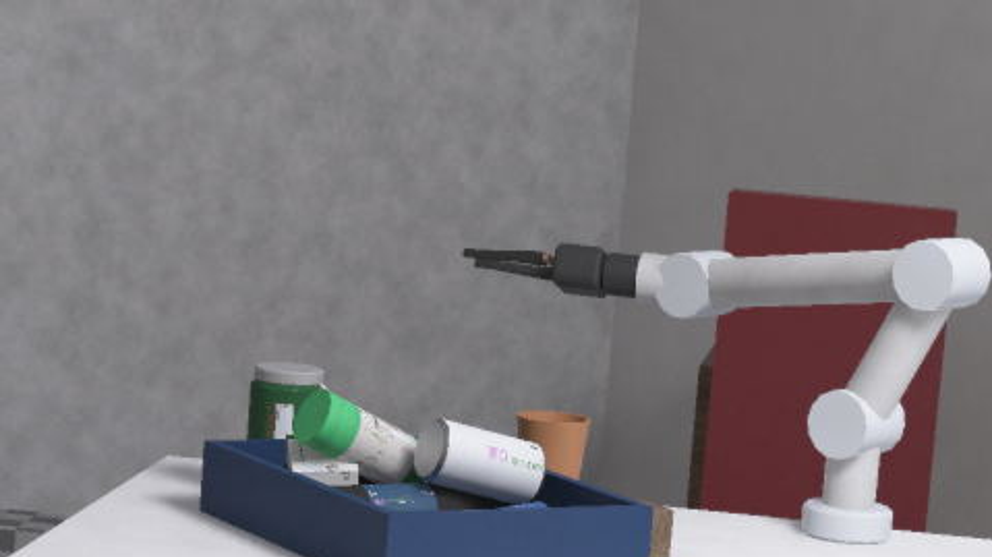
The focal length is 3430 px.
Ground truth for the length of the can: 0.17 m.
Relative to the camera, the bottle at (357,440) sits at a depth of 4.43 m.
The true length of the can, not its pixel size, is 0.17 m.
